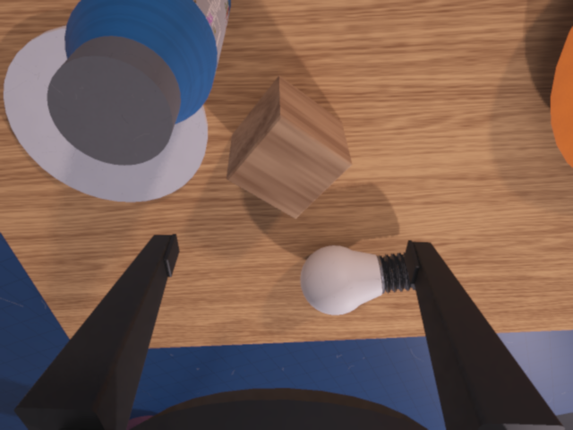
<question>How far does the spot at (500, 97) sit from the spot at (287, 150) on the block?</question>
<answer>11.9 cm.</answer>
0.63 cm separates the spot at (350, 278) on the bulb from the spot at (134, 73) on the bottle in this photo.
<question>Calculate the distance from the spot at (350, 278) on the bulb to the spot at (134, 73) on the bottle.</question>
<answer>It looks closer to 19.1 cm, so I'd double-check that 0.63 cm.</answer>
